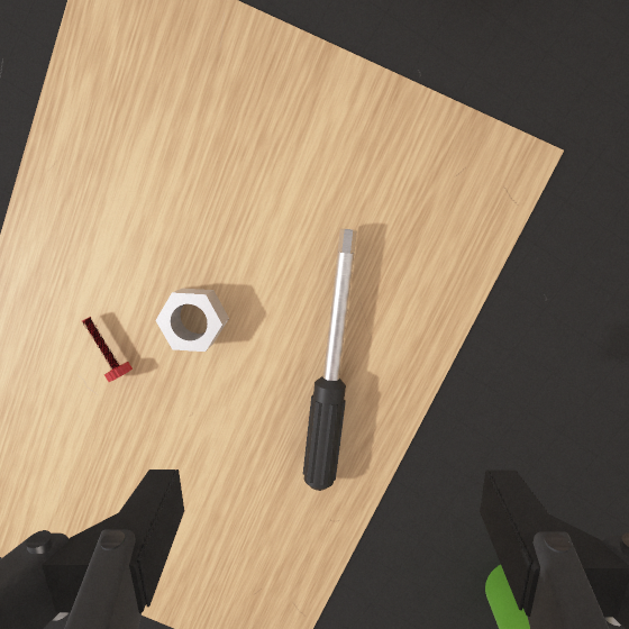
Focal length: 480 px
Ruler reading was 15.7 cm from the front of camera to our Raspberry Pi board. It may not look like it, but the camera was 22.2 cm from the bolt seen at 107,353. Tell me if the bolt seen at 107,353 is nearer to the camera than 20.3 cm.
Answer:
No.
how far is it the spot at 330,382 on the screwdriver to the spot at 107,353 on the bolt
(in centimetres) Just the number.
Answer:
10.4
